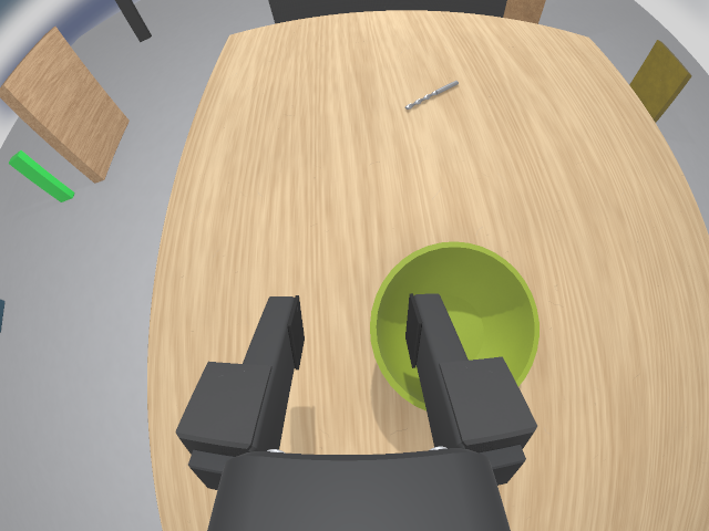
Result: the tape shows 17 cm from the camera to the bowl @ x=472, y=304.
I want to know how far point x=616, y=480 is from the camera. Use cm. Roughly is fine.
about 12 cm
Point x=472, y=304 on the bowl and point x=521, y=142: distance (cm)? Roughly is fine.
about 15 cm
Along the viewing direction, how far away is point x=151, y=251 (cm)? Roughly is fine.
about 102 cm
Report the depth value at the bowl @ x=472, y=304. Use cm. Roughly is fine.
17 cm
